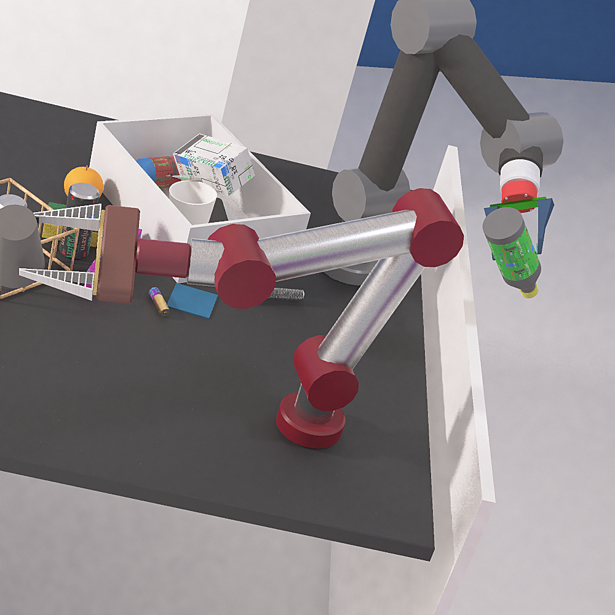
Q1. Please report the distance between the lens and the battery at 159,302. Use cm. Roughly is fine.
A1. 236

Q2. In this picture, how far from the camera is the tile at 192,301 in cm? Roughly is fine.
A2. 241

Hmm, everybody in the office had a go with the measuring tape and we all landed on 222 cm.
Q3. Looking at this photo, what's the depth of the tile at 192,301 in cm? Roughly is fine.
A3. 222

